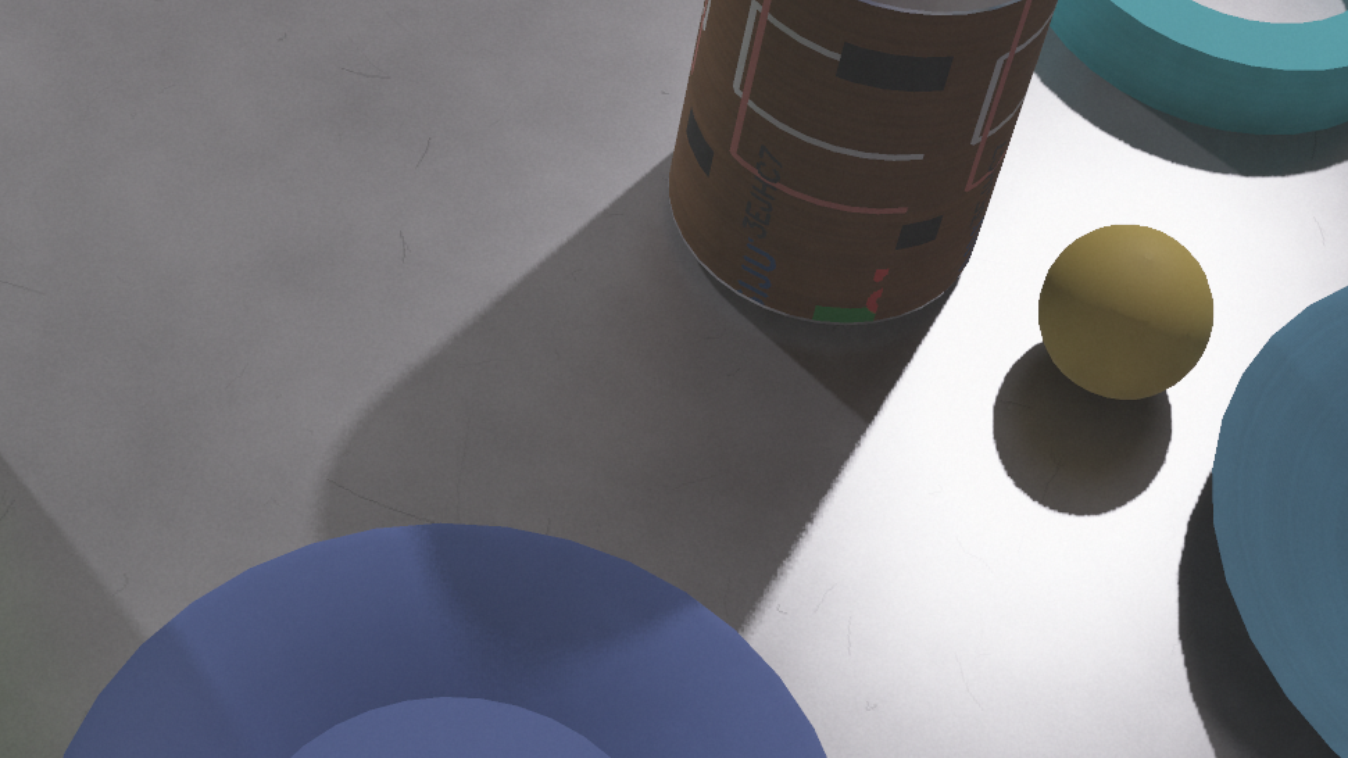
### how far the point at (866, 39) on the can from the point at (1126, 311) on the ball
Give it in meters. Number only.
0.093

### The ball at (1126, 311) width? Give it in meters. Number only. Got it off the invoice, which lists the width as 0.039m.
0.039

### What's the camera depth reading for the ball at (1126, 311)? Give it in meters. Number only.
0.616

